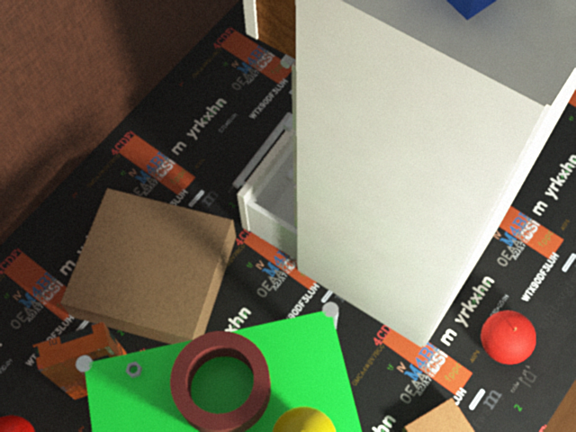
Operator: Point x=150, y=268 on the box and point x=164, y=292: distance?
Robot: Taking depth into account, point x=150, y=268 on the box and point x=164, y=292 are 1.7 inches apart.
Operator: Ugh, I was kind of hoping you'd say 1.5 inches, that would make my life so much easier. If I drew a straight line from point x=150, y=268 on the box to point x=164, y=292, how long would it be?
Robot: The direct distance between point x=150, y=268 on the box and point x=164, y=292 works out to 1.7 inches.
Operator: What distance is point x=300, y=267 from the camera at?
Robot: The depth of point x=300, y=267 is 49.2 inches.
